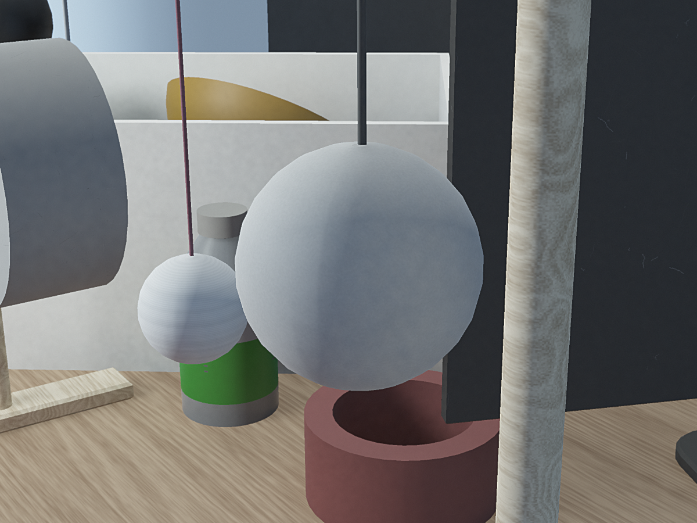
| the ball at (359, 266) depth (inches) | 10.9 |
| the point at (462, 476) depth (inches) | 22.6 |
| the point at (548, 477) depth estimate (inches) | 10.2 |
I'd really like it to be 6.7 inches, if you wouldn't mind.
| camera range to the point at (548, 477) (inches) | 10.2 |
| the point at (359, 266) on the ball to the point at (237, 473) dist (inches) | 15.4 |
